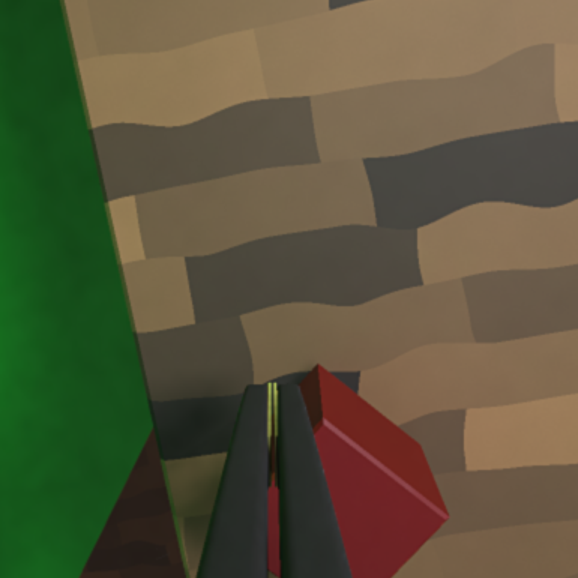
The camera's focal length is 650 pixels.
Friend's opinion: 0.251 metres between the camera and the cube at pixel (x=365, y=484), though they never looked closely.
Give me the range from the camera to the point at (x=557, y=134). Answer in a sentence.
The camera is 0.204 metres from the point at (x=557, y=134).
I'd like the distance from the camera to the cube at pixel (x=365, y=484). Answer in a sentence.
It's roughly 0.182 metres from the lens.
